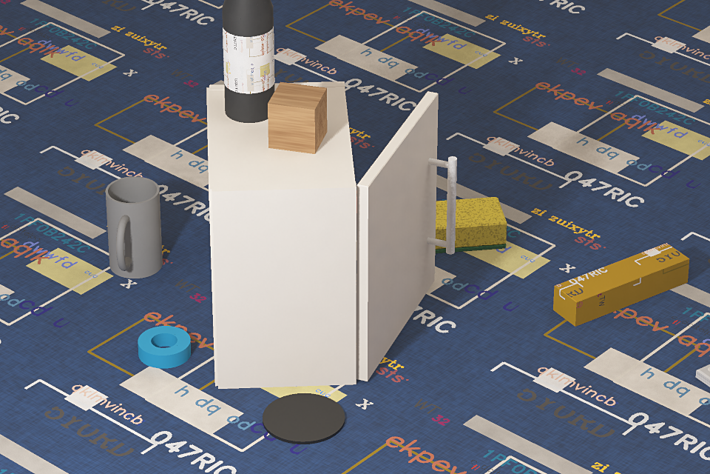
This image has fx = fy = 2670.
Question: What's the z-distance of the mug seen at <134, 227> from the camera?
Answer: 3.34 m

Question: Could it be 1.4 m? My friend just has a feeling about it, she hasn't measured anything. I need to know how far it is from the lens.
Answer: 3.34 m

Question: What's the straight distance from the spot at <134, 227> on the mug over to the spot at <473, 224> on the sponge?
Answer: 0.44 m

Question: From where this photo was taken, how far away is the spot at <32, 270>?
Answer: 3.4 m

